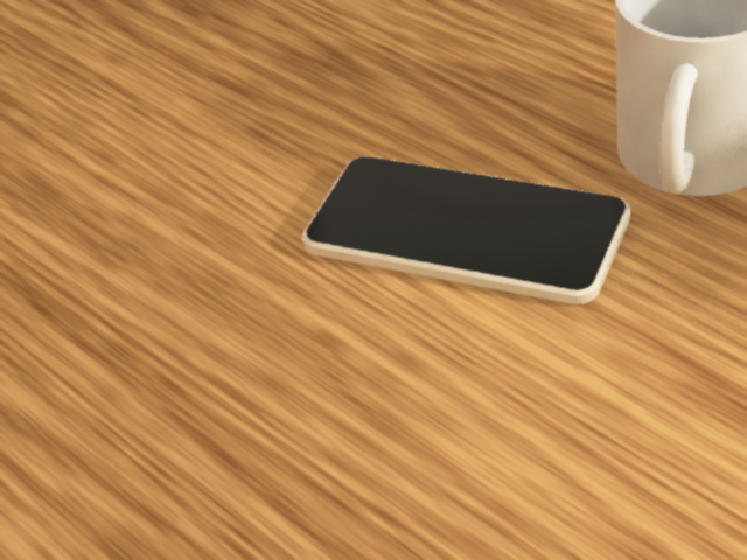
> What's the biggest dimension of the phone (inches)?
5.6 inches
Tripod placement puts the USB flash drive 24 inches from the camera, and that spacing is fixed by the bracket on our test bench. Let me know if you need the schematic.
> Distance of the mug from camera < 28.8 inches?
yes
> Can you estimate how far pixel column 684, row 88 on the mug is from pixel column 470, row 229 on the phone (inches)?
4.6 inches
